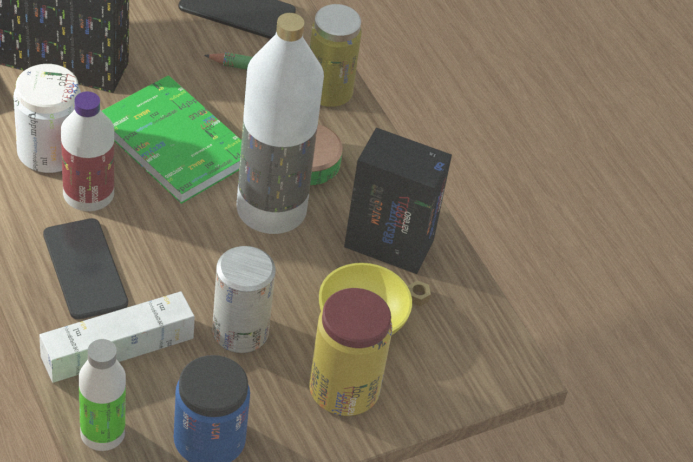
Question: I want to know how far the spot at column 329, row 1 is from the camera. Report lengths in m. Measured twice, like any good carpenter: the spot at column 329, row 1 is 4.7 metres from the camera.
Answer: 4.7 metres

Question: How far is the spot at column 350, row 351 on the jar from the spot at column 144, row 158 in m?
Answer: 0.56 metres

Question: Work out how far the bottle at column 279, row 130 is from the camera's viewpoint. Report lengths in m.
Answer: 2.49 metres

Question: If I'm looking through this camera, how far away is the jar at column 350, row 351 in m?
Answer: 2.34 metres

